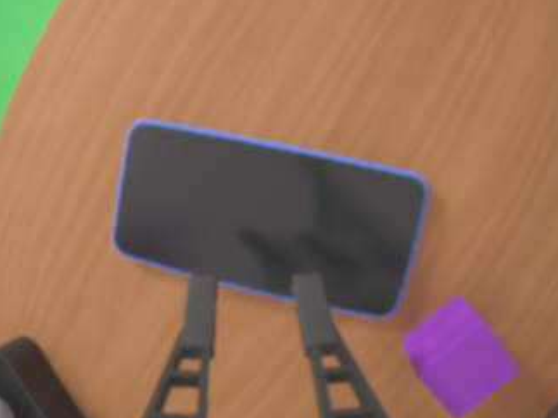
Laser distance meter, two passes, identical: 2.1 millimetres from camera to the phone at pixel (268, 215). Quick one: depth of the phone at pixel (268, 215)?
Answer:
About 171 millimetres, going by the photo. Is 2.1 millimetres a typo?
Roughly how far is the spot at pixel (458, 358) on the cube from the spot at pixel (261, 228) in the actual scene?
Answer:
105 millimetres
